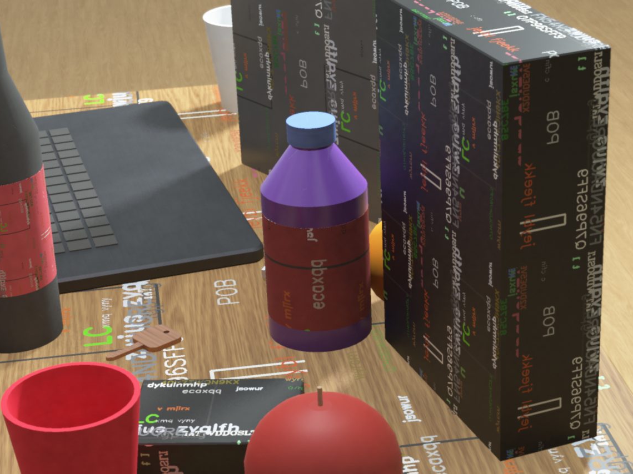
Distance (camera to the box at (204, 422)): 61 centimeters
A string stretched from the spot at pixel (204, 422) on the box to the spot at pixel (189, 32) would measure 248 centimeters.
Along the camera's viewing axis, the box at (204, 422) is 61 centimeters out.
